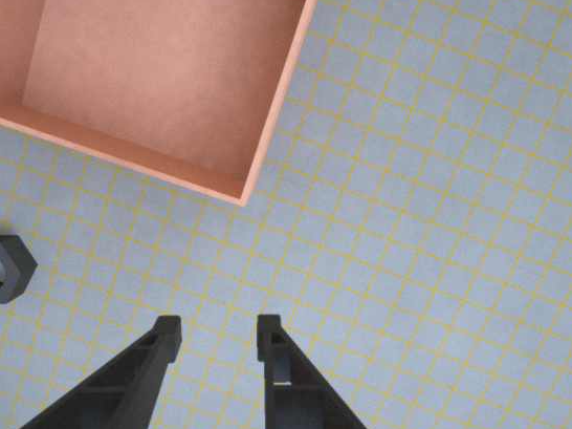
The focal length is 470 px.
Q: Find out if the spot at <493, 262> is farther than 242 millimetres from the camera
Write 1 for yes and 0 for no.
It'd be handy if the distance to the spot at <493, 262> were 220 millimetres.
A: 1
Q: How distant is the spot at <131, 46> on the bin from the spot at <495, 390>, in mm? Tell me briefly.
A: About 310 millimetres, straight-line.
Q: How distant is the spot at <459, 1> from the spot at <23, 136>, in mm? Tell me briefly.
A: They're about 267 millimetres apart.
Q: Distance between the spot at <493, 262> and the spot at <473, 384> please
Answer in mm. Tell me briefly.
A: roughly 81 millimetres
